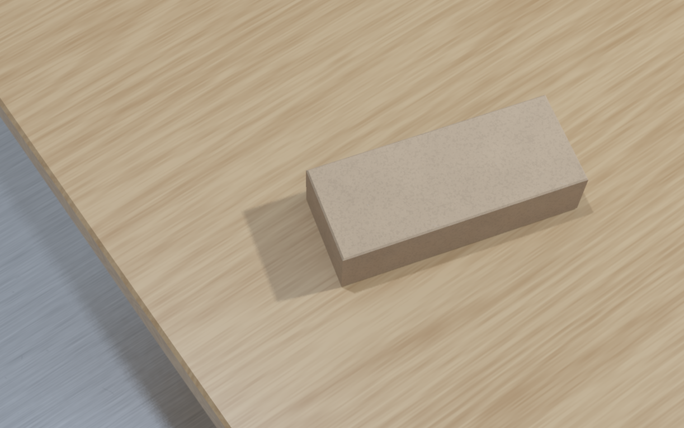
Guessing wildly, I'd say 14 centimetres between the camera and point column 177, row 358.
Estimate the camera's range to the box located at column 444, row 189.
60 centimetres.
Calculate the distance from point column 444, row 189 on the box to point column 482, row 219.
Approximately 2 centimetres.
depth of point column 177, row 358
Estimated at 60 centimetres.
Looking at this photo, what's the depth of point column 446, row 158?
Roughly 61 centimetres.
